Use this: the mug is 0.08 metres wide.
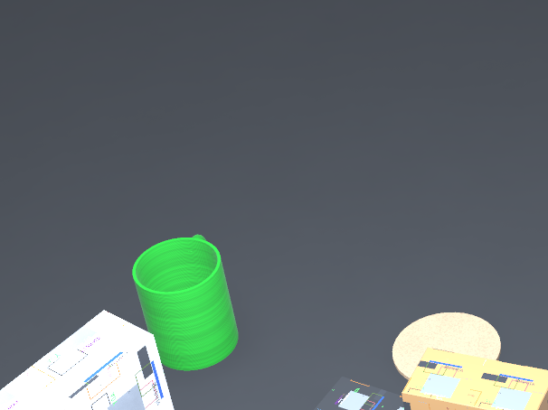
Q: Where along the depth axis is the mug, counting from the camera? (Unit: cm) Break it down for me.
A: True size ≈ 8.0 cm (as stated)
Endpoints: (144, 314), (228, 293)
Size in pixels = √((228 - 144)² + (314 - 293)²) = 87 px
Focal length ≈ 1760 px
Distance from the camera = focal length · true size / size in pixels = 1760 · 8.0 / 87 = 161.8 cm
